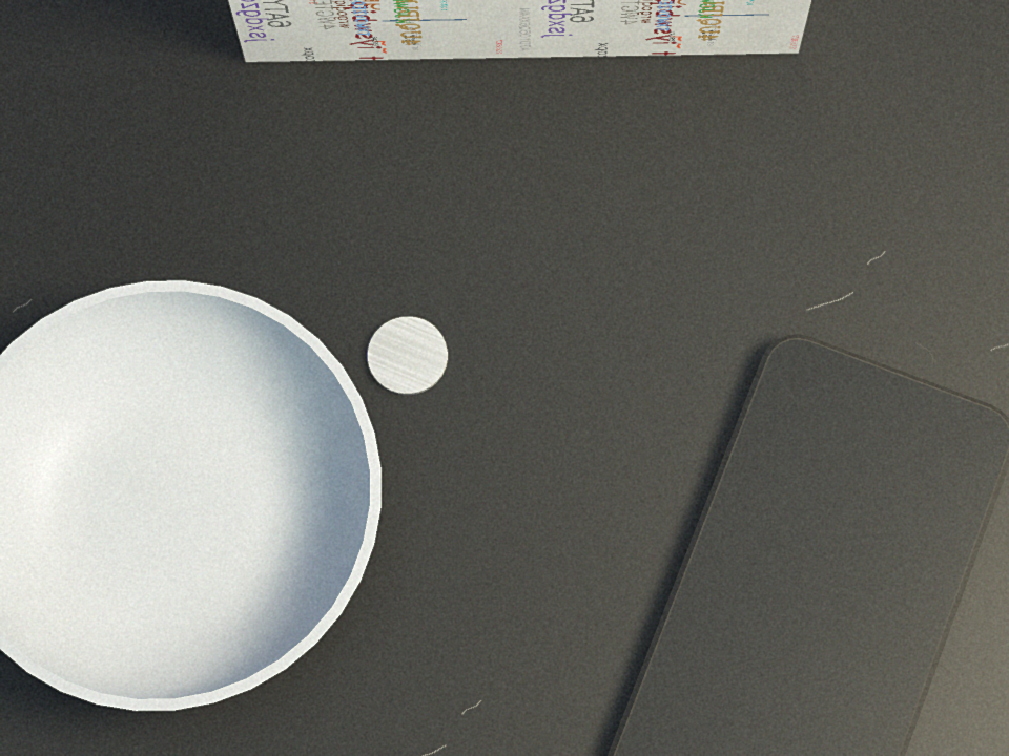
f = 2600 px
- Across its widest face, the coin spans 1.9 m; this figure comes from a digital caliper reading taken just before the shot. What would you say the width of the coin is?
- That 1.9 m doesn't fit this picture. I'd estimate 0.022 m.
